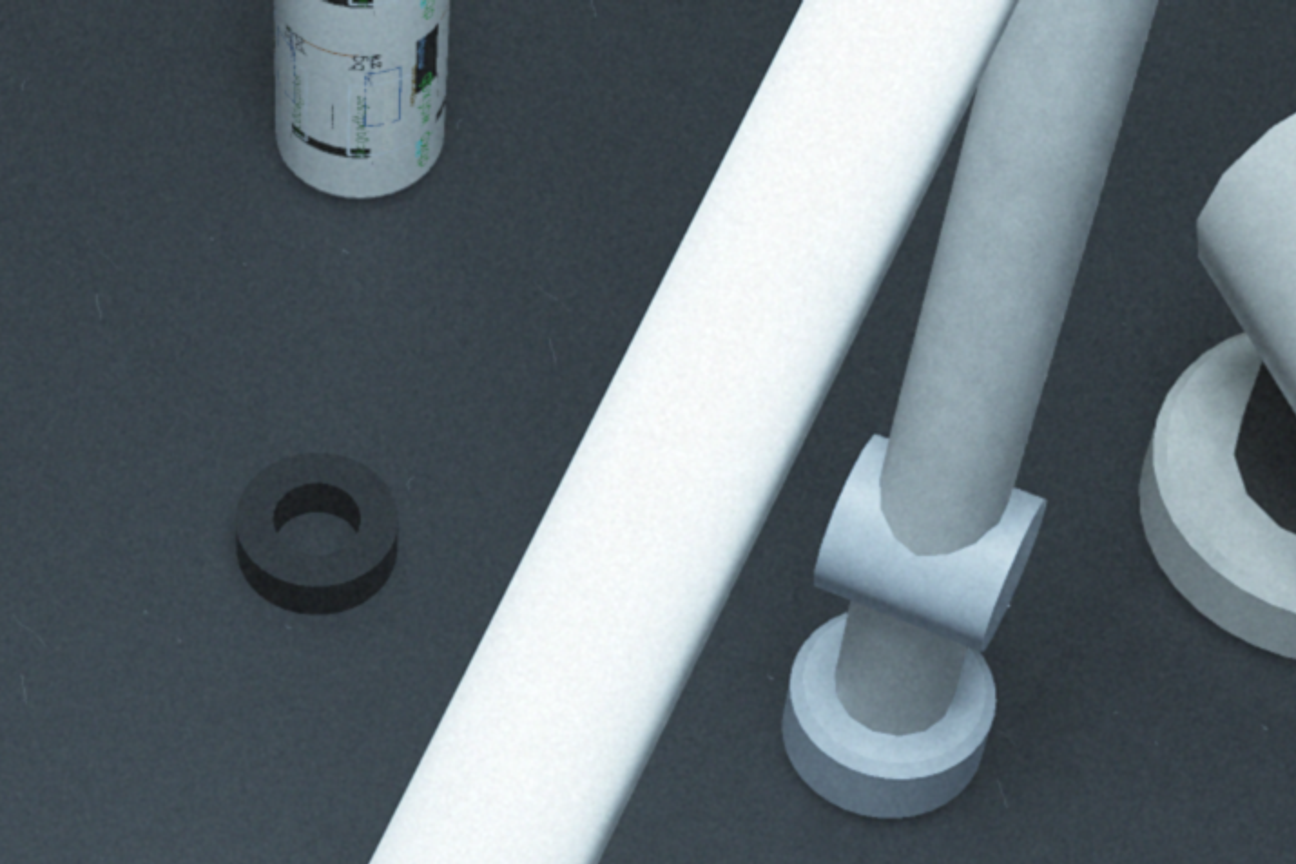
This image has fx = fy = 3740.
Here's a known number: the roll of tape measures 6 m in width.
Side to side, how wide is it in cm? Roughly 6 cm. The 6 m figure must have the wrong number or unit.
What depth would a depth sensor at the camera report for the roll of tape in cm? 135 cm
